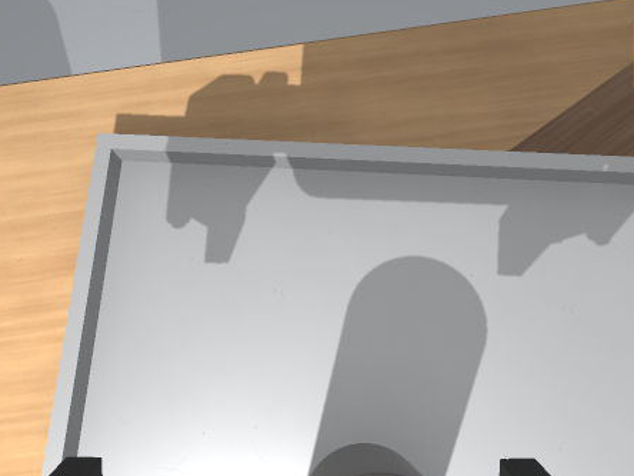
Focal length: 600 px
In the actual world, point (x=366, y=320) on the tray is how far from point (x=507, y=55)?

Roughly 13.1 centimetres.

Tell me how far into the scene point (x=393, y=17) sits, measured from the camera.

Roughly 96.2 centimetres from the viewpoint.

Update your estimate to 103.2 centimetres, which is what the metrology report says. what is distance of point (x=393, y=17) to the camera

That's given as 103.2 centimetres.

